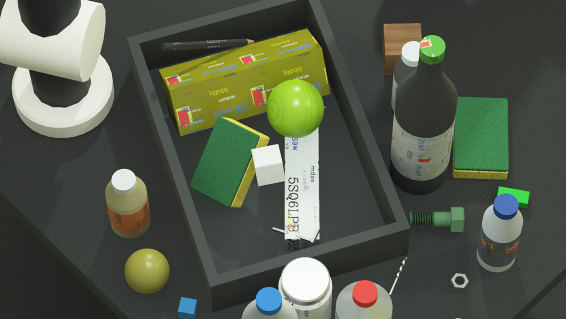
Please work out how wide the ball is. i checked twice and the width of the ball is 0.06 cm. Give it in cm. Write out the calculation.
0.06 cm can't be right, so I'll go by the picture.
Distance ≈ 237.8 cm
Edge pixels: (124, 271), (169, 271)
Size in the image = 169 - 124 = 45 px
Focal length ≈ 1910 px
Physical size = distance × size in the image / focal length = 237.8 × 45 / 1910 = 5.6 cm
